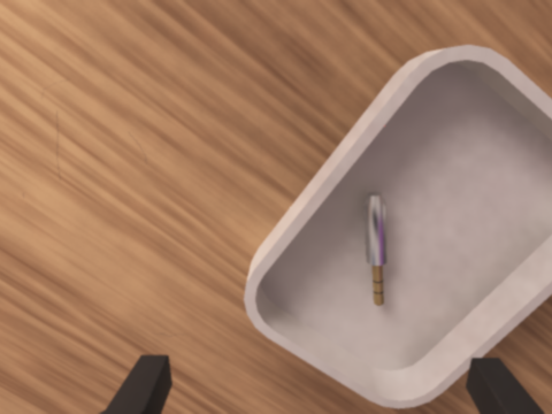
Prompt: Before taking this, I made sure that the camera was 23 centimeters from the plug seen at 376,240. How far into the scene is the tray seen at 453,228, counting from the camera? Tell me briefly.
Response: The depth at the tray seen at 453,228 is 23.9 centimeters.

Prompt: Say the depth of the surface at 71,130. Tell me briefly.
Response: The depth at the surface at 71,130 is 23.5 centimeters.

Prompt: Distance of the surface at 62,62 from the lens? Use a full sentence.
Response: The distance between the lens and the surface at 62,62 is 22.3 centimeters.

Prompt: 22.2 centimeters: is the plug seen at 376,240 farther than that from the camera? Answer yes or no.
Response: Yes.

